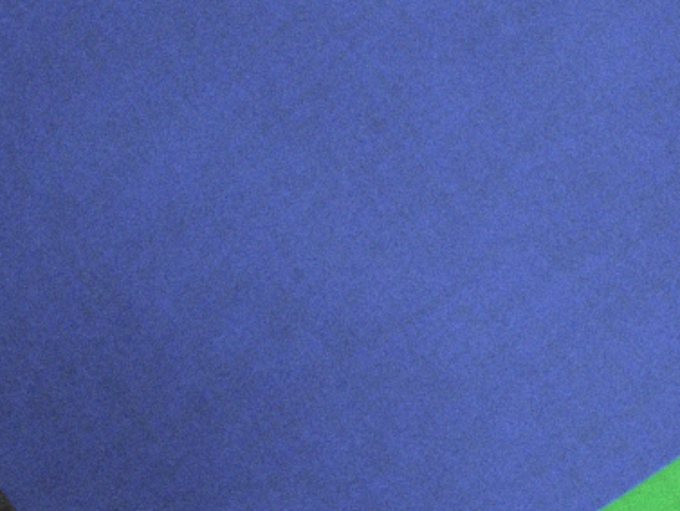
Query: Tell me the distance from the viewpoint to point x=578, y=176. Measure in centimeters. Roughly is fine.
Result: 22 cm
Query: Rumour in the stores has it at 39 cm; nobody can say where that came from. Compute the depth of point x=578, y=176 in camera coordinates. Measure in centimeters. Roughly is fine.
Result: 22 cm
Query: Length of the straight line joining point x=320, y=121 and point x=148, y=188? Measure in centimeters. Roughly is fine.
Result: 8 cm
